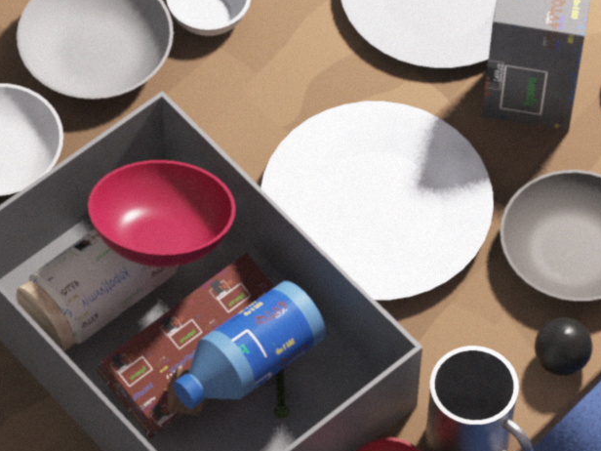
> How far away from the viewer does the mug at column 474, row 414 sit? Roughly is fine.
about 2.6 m
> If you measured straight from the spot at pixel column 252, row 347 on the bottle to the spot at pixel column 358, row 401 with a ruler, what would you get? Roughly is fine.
about 0.1 m
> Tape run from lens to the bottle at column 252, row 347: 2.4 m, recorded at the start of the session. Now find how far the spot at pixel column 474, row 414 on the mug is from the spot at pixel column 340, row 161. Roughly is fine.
about 0.3 m
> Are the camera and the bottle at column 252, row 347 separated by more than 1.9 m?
yep
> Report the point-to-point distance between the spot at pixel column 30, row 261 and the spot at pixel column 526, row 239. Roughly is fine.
about 0.5 m
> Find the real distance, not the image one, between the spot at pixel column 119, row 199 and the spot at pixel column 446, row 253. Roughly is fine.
about 0.3 m
